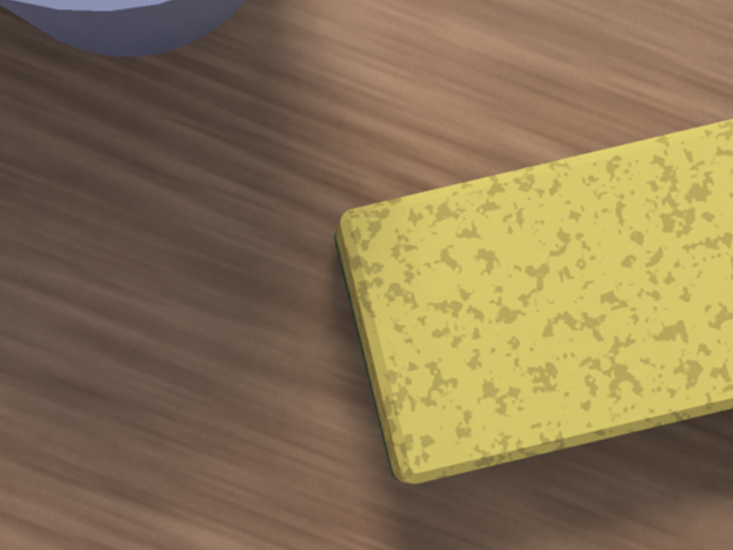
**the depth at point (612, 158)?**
About 40.7cm.

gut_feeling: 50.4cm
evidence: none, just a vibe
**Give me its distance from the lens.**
About 40.7cm.

